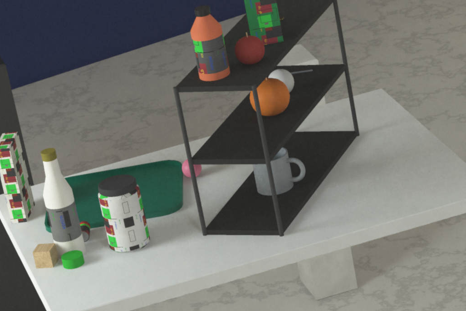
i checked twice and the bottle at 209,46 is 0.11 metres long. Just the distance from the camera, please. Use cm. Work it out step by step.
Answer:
Actual size = 11.0 cm (your figure)
Edge pixels: (201, 6), (216, 80)
Apparent size = √((216 - 201)² + (80 - 6)²) = 76 px
Focal length ≈ 2170 px
Distance from the camera = focal length · actual size / apparent size = 2170 · 11.0 / 76 = 314.1 cm
